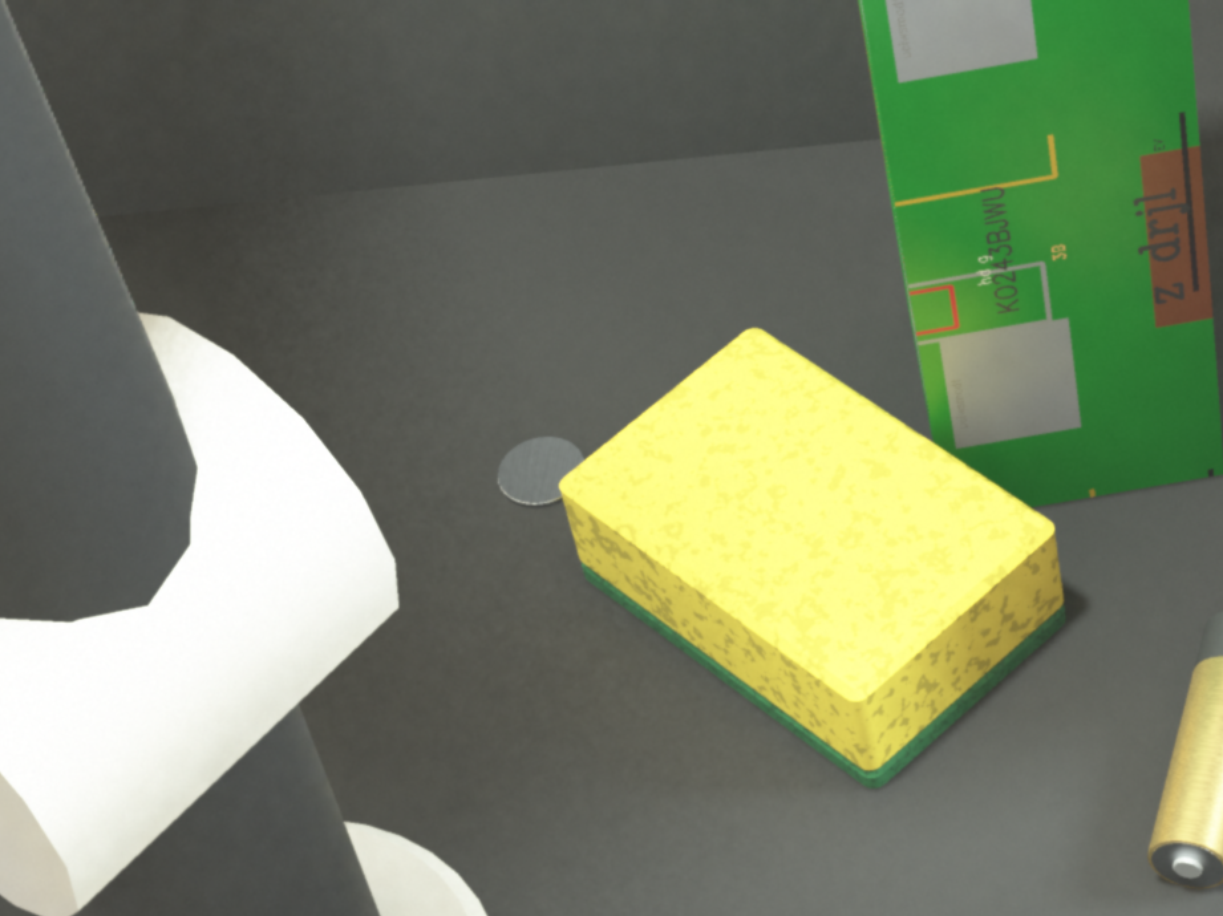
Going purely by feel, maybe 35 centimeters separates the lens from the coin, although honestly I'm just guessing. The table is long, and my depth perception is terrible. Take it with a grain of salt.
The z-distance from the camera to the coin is 93.4 centimeters.
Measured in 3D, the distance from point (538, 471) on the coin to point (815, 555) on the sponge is 10.3 centimeters.
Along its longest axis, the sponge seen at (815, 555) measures 10.7 centimeters.
